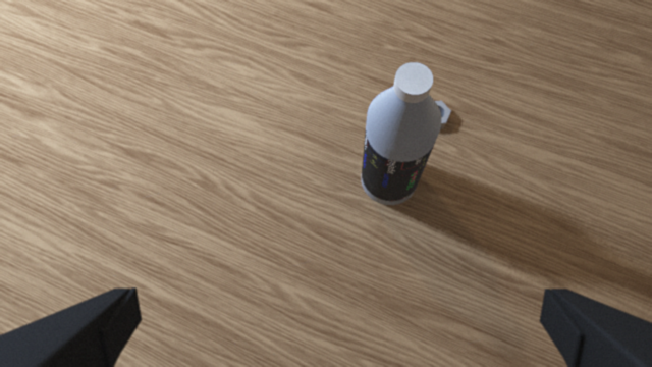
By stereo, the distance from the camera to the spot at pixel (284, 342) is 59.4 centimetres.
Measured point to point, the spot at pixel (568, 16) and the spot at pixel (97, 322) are 83.8 centimetres apart.
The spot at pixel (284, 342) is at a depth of 59.4 centimetres.
